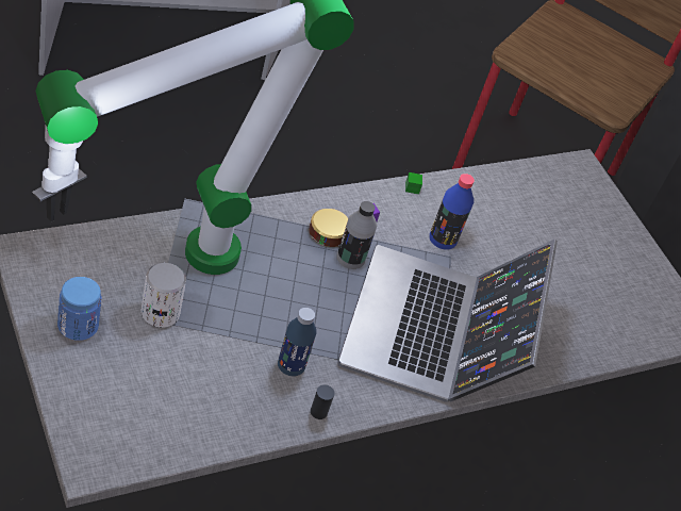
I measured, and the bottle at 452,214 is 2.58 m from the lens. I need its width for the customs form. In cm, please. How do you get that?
Depth = 258.0 cm (as stated)
Edges: (441, 206), (467, 216)
Span in pixels = sqrt((467 - 441)^2 + (216 - 206)^2) = 28 px
Focal length ≈ 1240 px
Physical span = depth * span in pixels / focal length = 258.0 * 28 / 1240 = 5.8 cm
